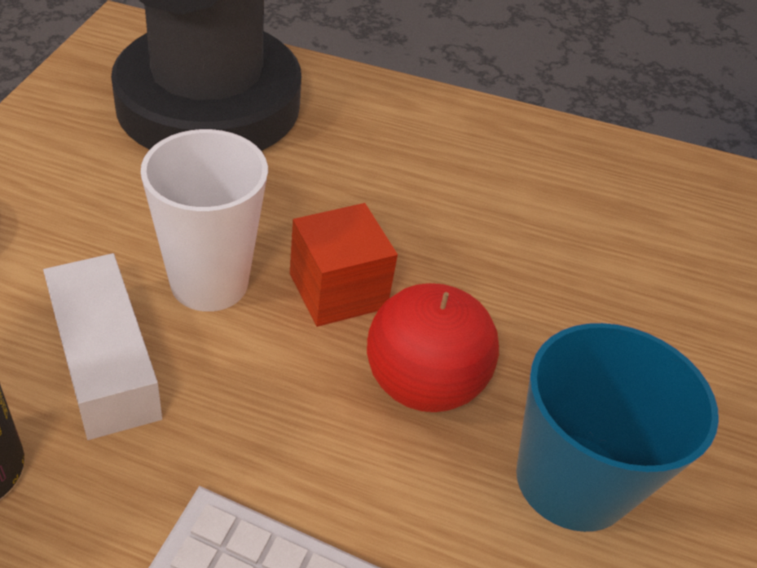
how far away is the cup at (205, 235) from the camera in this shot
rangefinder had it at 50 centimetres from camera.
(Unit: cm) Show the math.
Depth = 50.0 cm (given)
So the depth is 50.0 cm.
